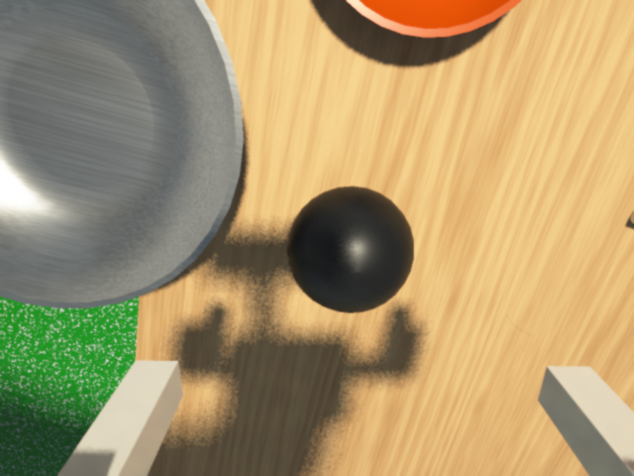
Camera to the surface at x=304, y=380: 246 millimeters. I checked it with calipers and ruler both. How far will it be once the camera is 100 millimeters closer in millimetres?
146
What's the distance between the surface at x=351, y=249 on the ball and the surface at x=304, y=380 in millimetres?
125
